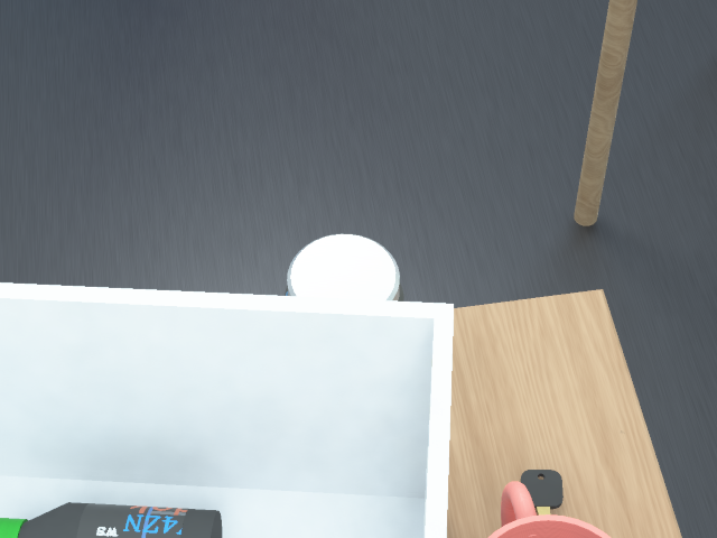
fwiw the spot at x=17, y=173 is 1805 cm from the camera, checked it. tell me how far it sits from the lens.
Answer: Roughly 1805 millimeters. The 1805 cm figure must have the wrong number or unit.
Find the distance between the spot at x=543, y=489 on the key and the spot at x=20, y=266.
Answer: It's about 1057 millimeters.
